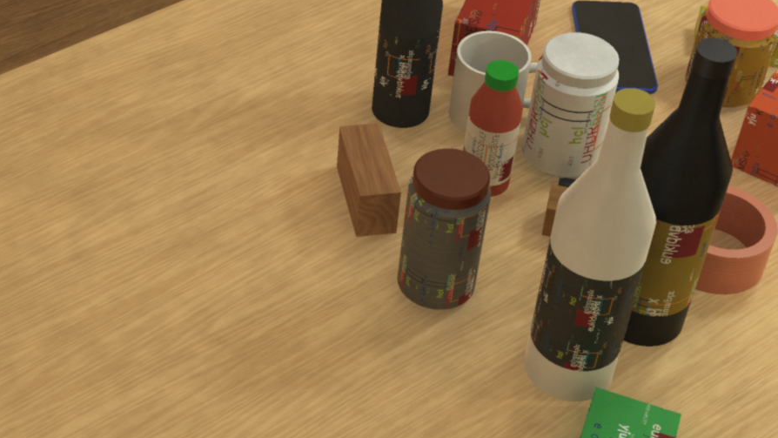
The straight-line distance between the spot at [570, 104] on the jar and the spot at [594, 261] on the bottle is 28 centimetres.
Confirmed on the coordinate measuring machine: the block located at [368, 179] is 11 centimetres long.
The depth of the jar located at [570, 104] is 136 centimetres.
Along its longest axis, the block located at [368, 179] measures 11 centimetres.
